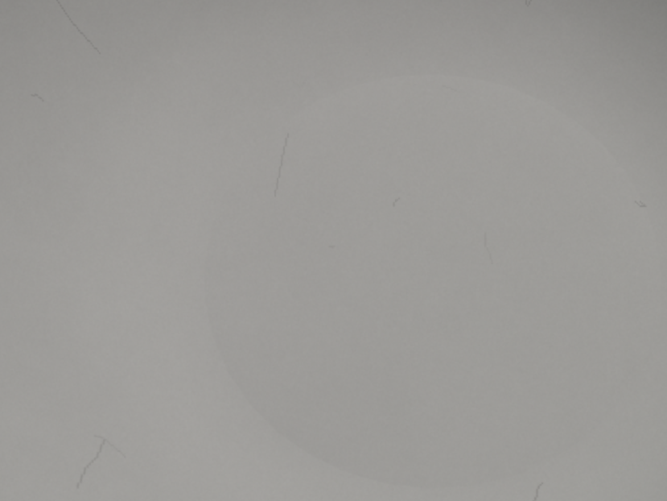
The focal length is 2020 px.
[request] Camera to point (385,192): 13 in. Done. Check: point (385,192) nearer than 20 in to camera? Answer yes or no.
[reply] Yes.
